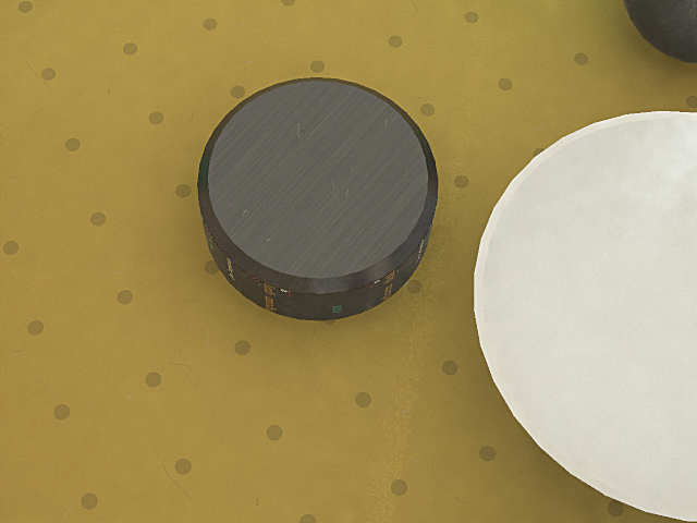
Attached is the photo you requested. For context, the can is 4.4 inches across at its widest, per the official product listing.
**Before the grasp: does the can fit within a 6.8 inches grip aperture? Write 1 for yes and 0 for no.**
1

